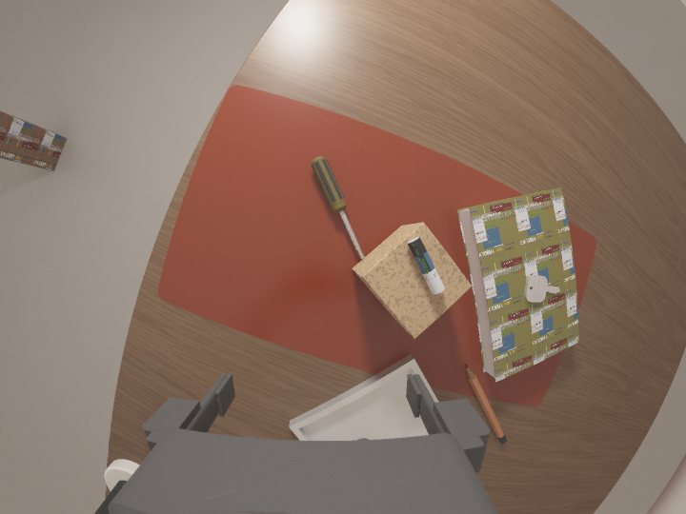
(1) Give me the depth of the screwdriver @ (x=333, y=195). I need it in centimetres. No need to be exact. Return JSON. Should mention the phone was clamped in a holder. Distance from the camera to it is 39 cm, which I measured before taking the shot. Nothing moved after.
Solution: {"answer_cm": 39}
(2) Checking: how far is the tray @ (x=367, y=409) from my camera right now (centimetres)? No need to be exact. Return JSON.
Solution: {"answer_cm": 43}
